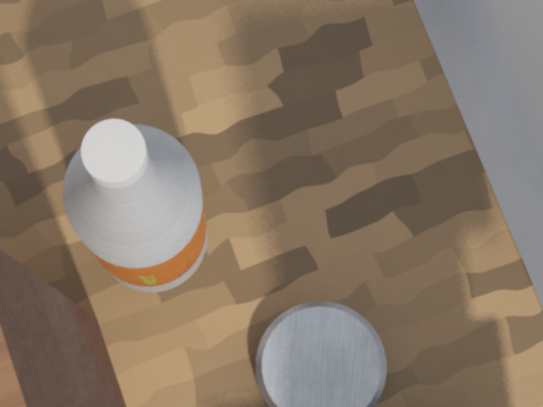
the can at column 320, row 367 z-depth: 86.5 cm
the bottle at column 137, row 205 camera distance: 67.6 cm
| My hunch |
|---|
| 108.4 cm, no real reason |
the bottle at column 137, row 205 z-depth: 67.6 cm
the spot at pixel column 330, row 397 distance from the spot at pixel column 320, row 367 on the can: 2 cm
